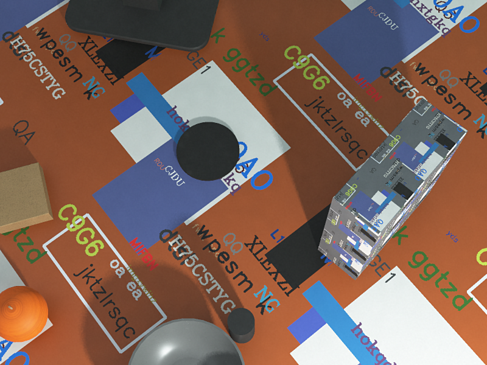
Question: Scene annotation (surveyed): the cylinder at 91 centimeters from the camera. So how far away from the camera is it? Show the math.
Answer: Depth ≈ 91.0 cm (as stated)
Answer: 91.0 cm
